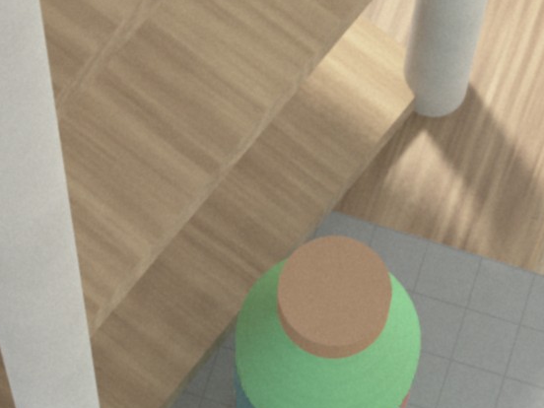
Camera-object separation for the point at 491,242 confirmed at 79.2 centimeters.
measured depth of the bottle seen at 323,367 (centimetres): 66.4
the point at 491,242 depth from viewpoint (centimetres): 79.2
